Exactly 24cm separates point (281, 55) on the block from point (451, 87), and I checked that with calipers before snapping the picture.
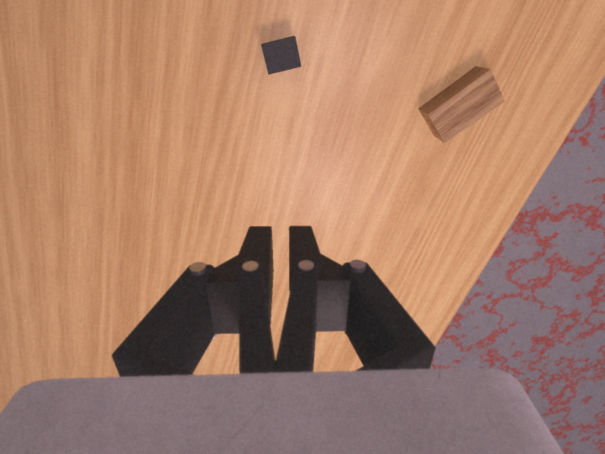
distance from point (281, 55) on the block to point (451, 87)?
24cm

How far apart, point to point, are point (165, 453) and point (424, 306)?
70.6cm

